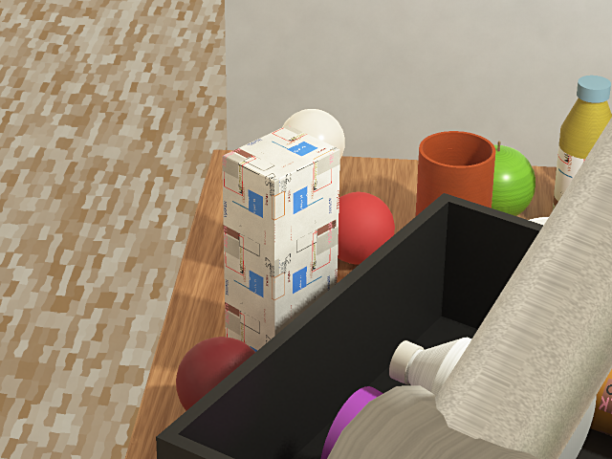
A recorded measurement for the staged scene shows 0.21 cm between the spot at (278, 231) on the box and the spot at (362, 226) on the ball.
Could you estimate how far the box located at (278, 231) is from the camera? 1.31 m
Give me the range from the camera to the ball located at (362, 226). 1.51 m
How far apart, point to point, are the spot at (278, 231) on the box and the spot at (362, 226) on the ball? It looks closer to 0.21 m, so I'd double-check that 0.21 cm.
